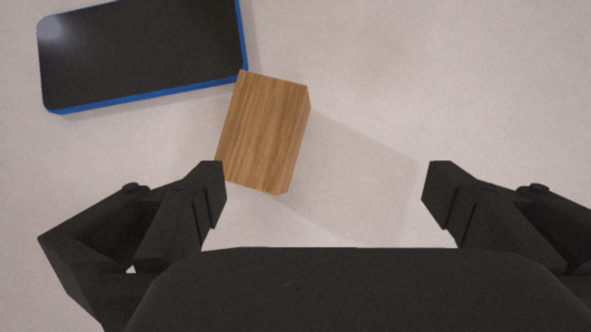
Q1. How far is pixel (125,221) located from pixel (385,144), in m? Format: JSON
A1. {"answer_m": 0.158}

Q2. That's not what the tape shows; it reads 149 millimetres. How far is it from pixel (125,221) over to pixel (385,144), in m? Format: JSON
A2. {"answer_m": 0.149}

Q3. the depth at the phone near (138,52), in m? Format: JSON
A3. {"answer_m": 0.19}

